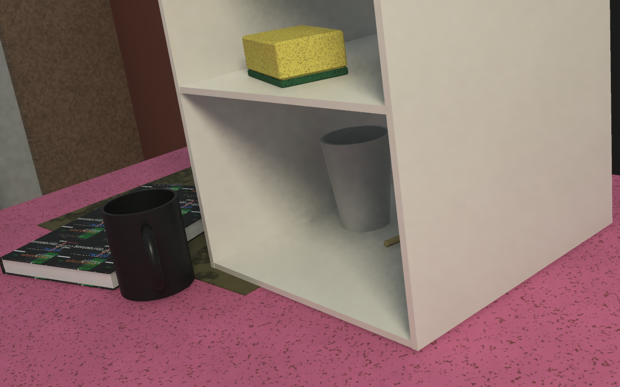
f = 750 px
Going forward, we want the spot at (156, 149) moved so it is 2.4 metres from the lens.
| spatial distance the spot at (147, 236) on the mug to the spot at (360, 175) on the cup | 0.213 metres |
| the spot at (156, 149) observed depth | 2.748 metres |
